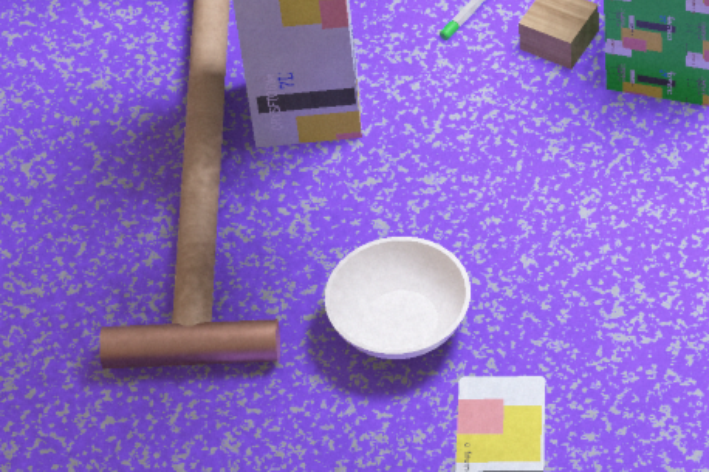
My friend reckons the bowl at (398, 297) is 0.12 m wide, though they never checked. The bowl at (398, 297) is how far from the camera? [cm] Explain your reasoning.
Physical size ≈ 9.1 cm
Edges: (325, 297), (469, 297)
Size in the image = 469 - 325 = 144 px
Focal length ≈ 3110 px
Depth = focal length · physical size / size in the image = 3110 · 9.1 / 144 = 196.5 cm
